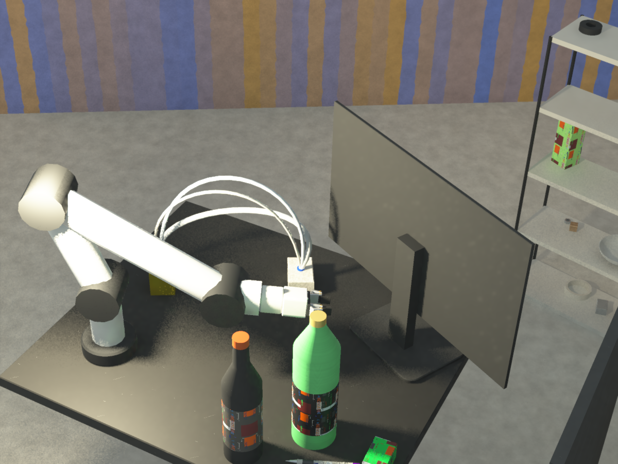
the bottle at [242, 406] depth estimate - 1.9 metres
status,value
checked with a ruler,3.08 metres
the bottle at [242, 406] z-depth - 3.08 metres
